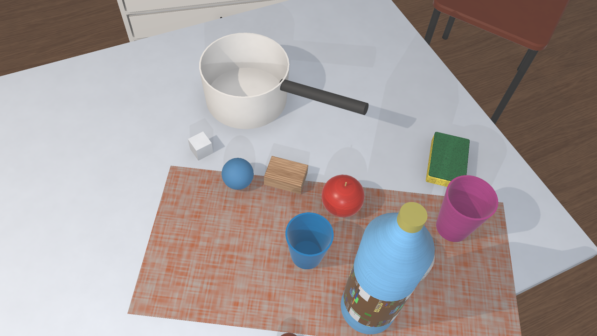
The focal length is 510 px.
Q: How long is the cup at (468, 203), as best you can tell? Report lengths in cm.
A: About 11.6 centimeters
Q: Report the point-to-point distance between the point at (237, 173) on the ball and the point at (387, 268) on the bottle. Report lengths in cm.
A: About 36.9 centimeters
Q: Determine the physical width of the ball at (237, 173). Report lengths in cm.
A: About 5.5 centimeters
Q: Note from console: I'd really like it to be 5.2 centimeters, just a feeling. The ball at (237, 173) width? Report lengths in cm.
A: About 5.5 centimeters
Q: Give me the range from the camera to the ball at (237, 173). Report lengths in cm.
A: About 87.3 centimeters
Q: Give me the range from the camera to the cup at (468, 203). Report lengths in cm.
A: About 87.2 centimeters
